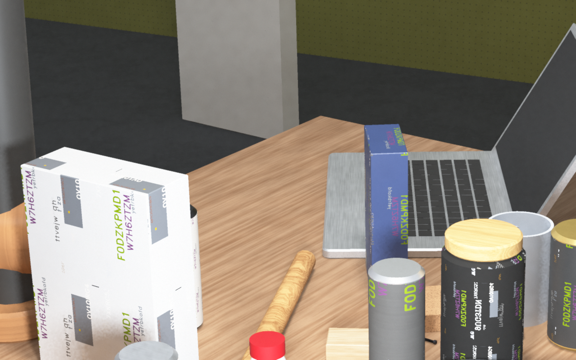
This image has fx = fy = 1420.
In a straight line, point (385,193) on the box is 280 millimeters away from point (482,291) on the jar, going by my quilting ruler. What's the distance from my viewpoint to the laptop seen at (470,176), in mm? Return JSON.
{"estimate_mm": 2350}
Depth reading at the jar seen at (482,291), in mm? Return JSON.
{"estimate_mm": 1651}
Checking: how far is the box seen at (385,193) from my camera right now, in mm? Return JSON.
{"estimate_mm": 1890}
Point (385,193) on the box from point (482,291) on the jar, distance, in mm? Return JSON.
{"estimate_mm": 280}
